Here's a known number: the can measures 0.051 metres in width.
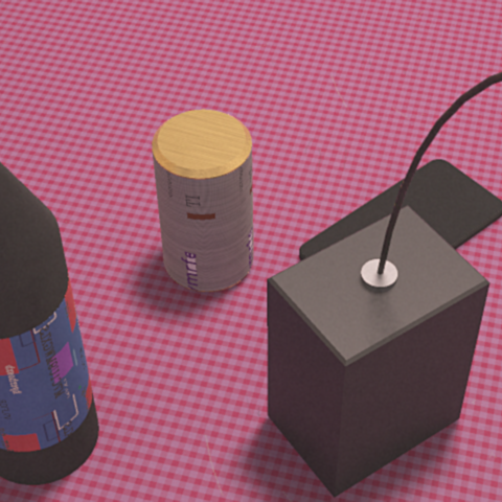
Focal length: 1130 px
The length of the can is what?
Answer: 0.106 metres
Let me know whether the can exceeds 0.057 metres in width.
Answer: No
